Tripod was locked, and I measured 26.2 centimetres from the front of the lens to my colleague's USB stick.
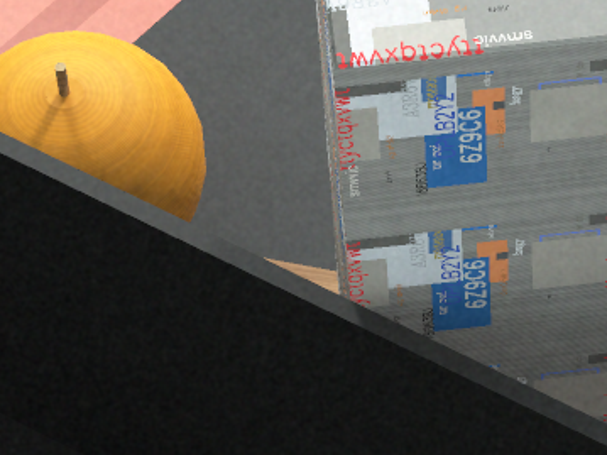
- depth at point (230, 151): 108.2 centimetres.
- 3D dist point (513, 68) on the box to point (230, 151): 23.5 centimetres.
